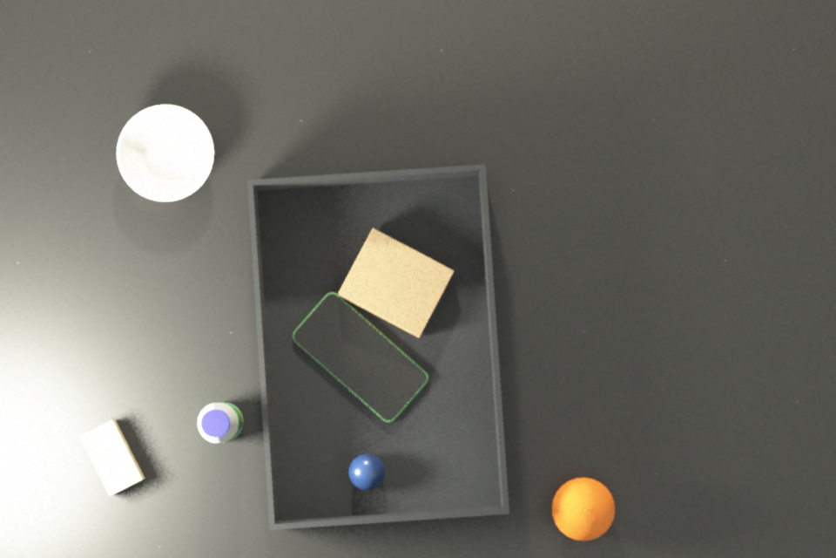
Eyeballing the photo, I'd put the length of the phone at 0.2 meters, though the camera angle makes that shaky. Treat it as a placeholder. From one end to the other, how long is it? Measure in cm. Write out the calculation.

Depth ≈ 276.2 cm
Opposite edges: (310, 313), (410, 401)
Span in pixels = √((410 - 310)² + (401 - 313)²) = 133 px
Focal length ≈ 2490 px
Physical span = depth · span in pixels / focal length = 276.2 · 133 / 2490 = 14.8 cm
